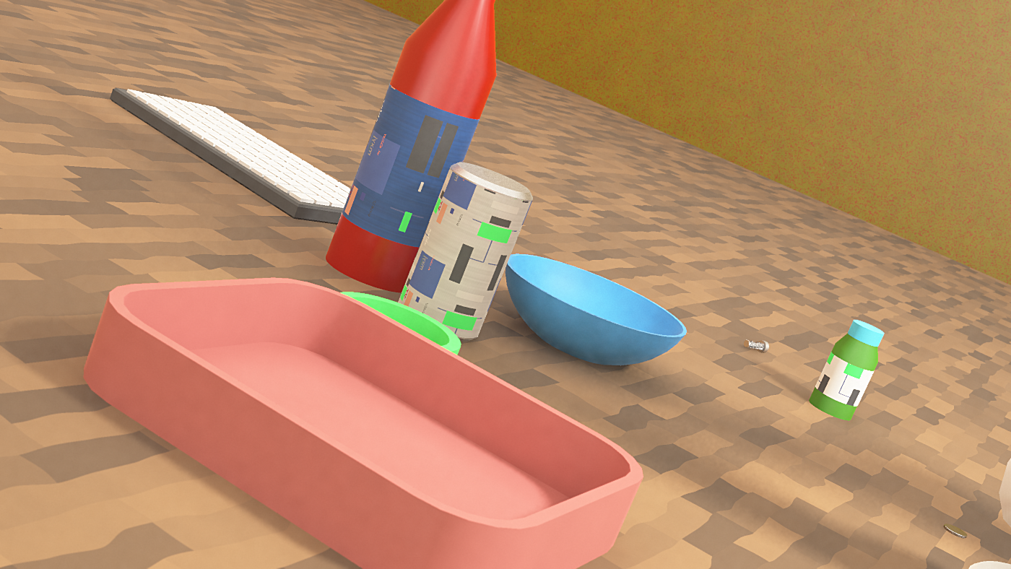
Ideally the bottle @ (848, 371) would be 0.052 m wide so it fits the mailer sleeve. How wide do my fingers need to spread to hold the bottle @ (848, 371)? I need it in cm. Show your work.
Distance ≈ 128.8 cm
Endpoints: (827, 359), (870, 379)
Size in the image = √((870 - 827)² + (379 - 359)²) = 47 px
Focal length ≈ 1400 px
Actual size = distance × size in the image / focal length = 128.8 × 47 / 1400 = 4.3 cm
